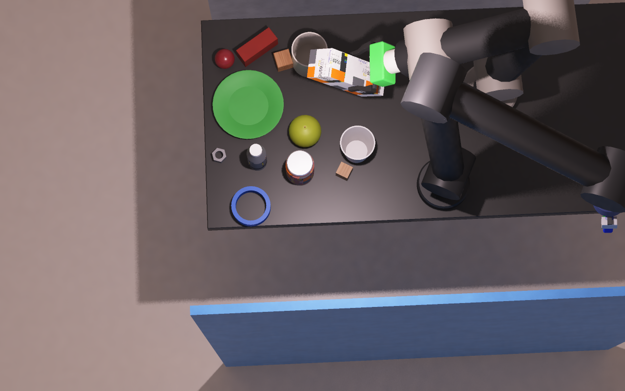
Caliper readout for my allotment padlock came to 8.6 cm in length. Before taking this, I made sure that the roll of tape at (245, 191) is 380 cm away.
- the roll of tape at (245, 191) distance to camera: 380 cm
